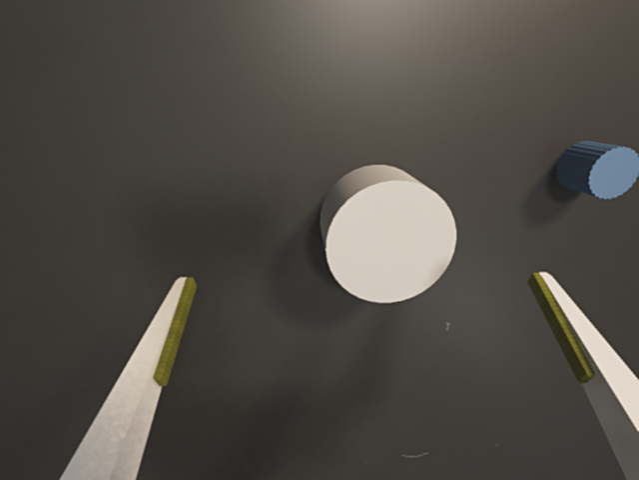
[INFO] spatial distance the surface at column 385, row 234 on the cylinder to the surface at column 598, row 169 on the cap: 99 millimeters
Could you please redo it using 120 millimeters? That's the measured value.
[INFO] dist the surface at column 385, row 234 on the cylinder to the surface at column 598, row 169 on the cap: 120 millimeters
